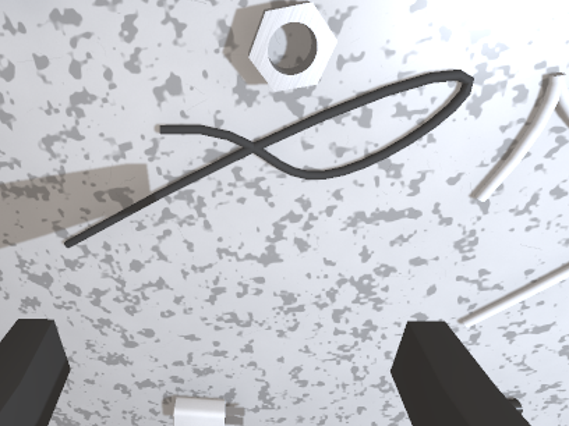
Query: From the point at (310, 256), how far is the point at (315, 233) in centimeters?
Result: 1.7
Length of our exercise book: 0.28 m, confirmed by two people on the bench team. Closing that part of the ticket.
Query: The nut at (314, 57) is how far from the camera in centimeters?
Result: 16.8
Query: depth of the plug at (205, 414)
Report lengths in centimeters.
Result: 29
